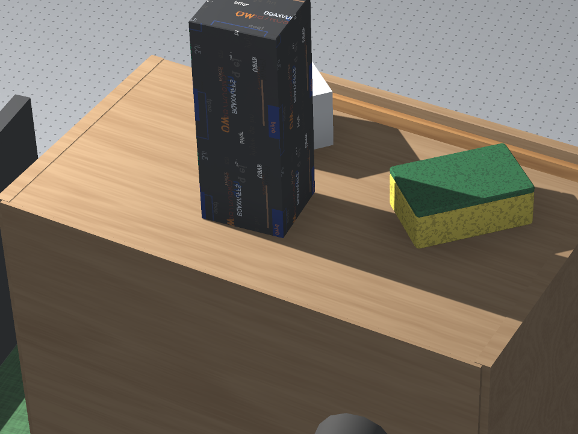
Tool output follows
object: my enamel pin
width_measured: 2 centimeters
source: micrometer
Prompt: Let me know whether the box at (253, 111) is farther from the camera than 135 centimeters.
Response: yep

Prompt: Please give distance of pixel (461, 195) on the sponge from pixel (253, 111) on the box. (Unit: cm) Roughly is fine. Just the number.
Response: 19

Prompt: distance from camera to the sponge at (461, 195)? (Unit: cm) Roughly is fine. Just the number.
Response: 168

